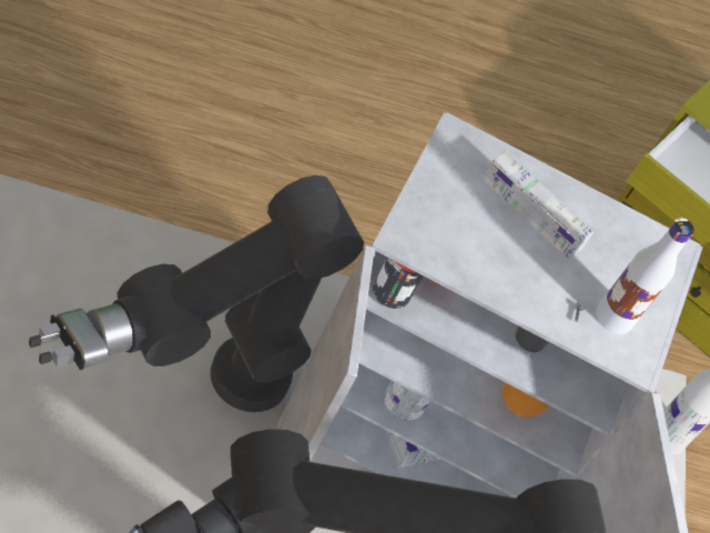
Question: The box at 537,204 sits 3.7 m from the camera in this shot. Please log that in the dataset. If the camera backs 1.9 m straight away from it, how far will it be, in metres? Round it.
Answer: 5.6 m

